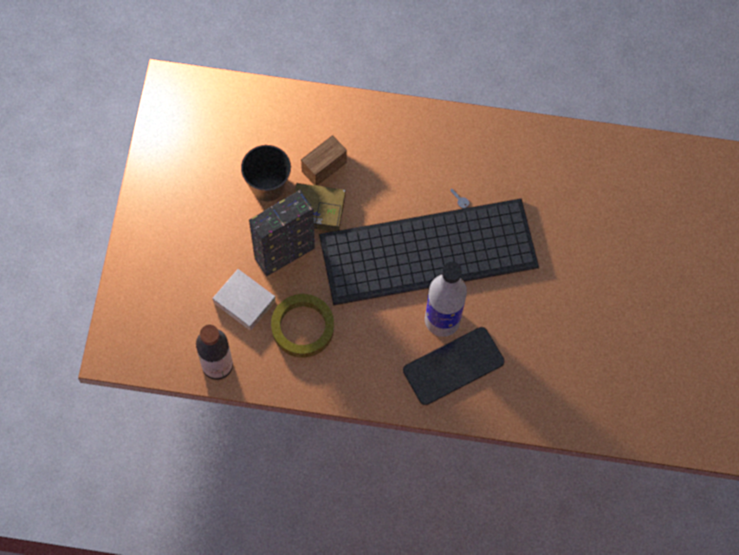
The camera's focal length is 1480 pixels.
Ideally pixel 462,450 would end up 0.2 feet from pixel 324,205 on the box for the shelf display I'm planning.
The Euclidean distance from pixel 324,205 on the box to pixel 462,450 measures 2.9 feet.
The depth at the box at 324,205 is 8.3 feet.
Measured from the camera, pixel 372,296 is 8.2 feet away.
